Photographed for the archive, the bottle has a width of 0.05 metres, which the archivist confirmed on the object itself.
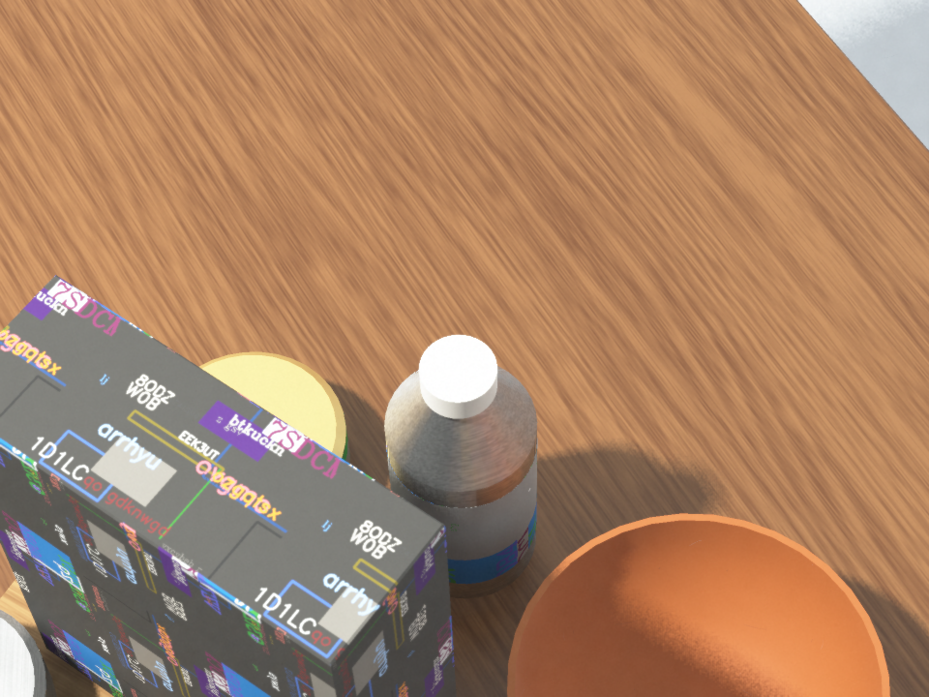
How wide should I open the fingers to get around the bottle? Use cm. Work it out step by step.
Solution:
Actual size = 5.0 cm (from the question)
Answer: 5.0 cm
